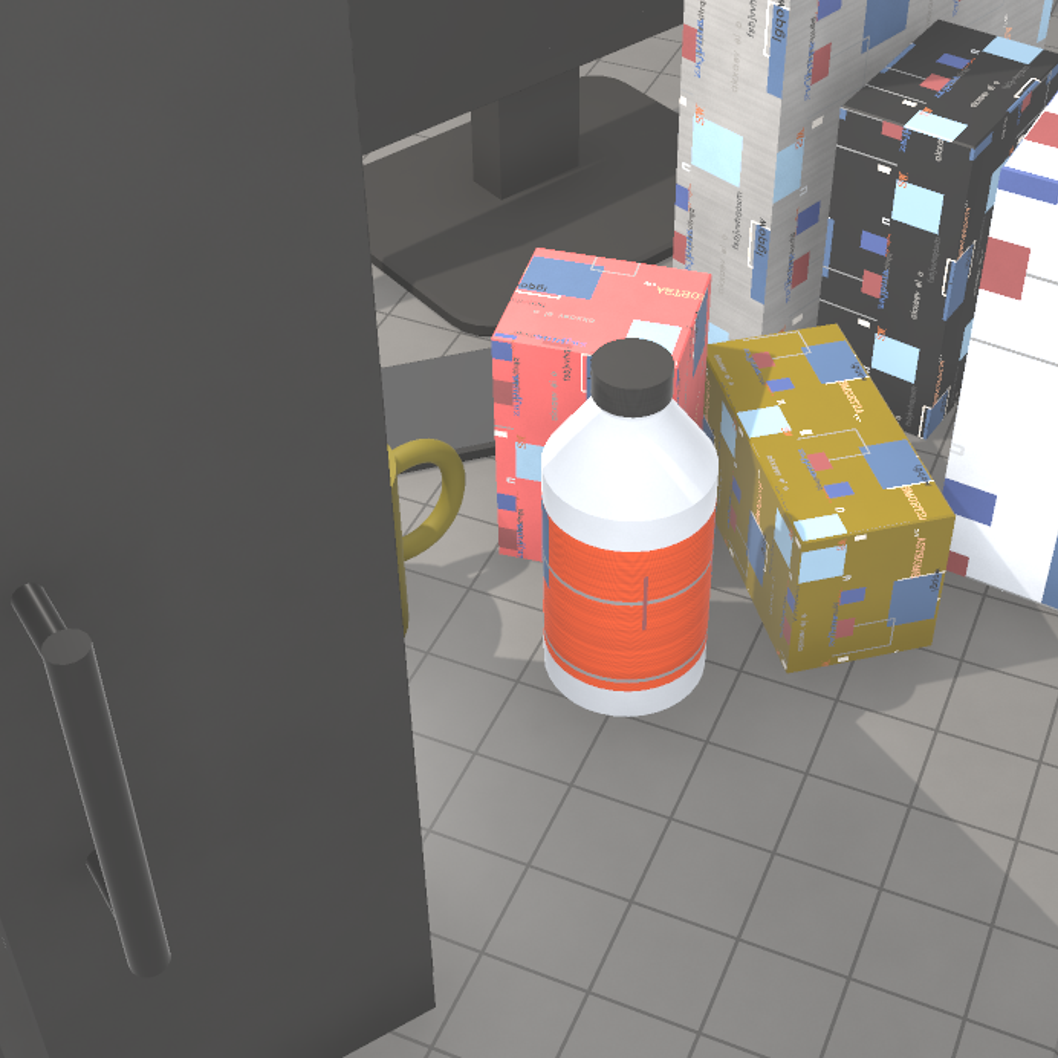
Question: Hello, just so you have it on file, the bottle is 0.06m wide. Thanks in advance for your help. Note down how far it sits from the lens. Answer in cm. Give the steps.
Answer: Actual size = 6.0 cm (your figure)
Opposite edges: (541, 527), (714, 527)
Size in pixels = 714 - 541 = 173 px
Focal length: about 1830 px
Distance = focal length * actual size / size in pixels = 1830 * 6.0 / 173 = 63.5 cm
